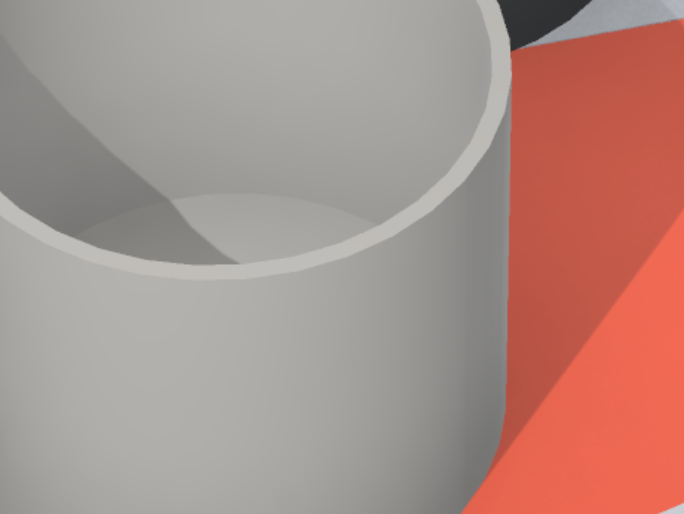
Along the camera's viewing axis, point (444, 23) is 84 centimeters out.
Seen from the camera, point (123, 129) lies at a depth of 88 centimeters.
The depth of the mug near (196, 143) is 89 centimeters.
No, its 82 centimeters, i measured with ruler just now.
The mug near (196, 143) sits 82 centimeters from the camera.
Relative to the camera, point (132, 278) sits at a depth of 73 centimeters.
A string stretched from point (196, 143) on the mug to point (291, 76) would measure 2 centimeters.
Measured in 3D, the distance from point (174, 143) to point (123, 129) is 1 centimeter.
